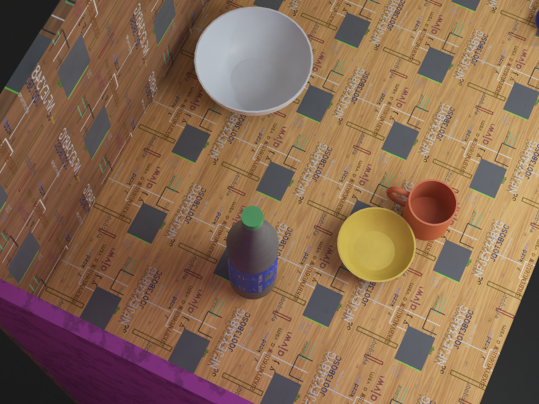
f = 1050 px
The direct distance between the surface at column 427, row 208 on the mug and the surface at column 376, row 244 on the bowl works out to 0.11m.
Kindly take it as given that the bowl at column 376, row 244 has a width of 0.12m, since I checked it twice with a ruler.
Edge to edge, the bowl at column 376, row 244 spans 0.12m.
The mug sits 1.67m from the camera.
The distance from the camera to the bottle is 1.44m.
